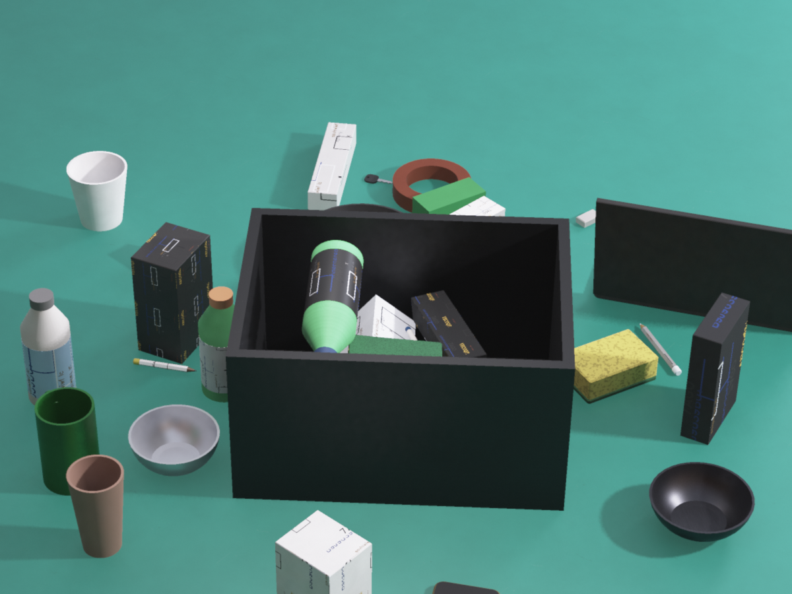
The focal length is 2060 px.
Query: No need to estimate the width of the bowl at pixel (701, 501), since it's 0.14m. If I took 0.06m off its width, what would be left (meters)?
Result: 0.08m
